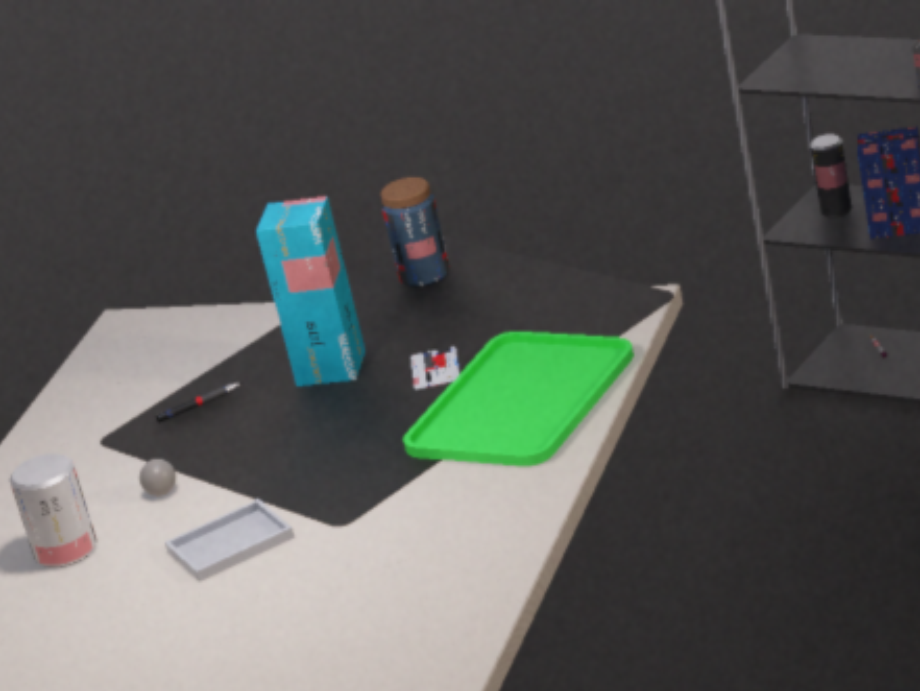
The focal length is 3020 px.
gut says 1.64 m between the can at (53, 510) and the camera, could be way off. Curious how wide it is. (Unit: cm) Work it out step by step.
Distance from the camera ≈ 336.9 cm
Edges: (23, 520), (85, 501)
Size in pixels = √((85 − 23)² + (520 − 501)²) = 65 px
True size = distance from the camera × size in pixels / focal length = 336.9 × 65 / 3020 = 7.3 cm
